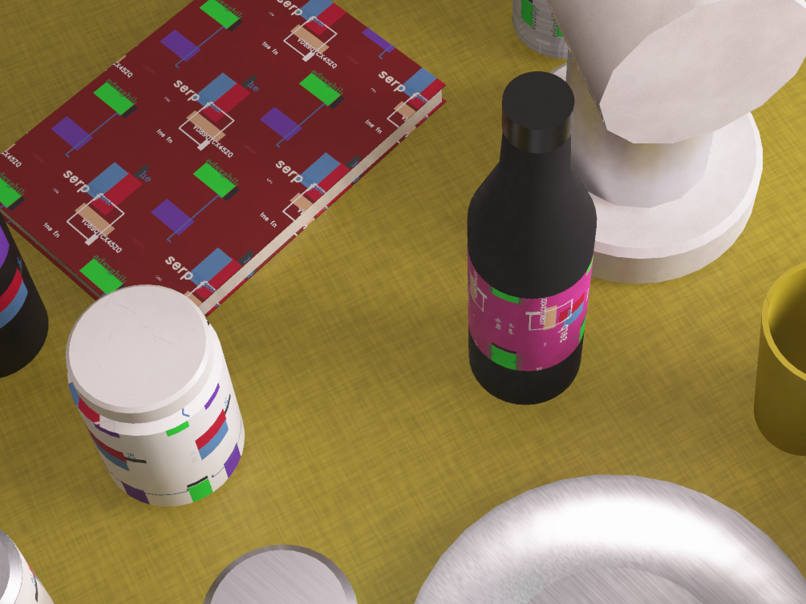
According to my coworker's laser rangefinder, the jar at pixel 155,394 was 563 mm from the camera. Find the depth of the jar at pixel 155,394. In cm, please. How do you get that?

Depth = 56.3 cm (from the question)
So the depth is 56.3 cm.
